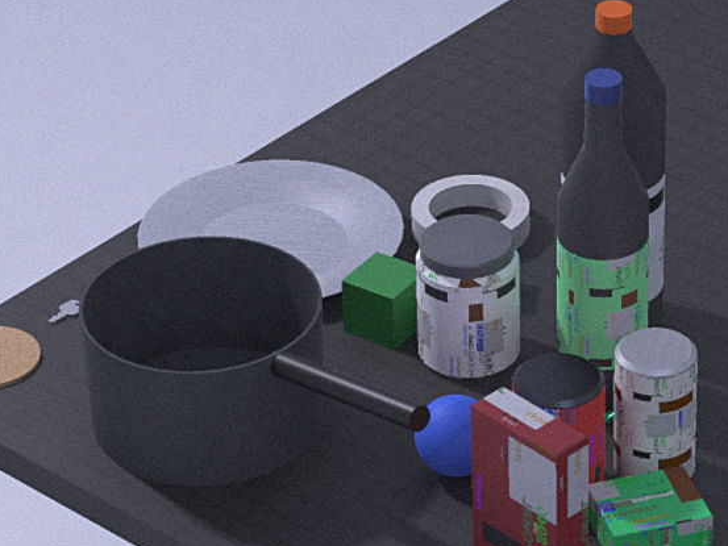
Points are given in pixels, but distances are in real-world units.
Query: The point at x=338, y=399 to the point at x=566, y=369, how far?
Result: approximately 0.19 m
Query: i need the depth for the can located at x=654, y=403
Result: approximately 2.71 m
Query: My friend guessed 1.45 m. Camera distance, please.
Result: approximately 2.71 m
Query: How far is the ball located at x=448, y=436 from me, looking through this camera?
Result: approximately 2.75 m
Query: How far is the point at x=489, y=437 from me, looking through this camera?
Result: approximately 2.59 m
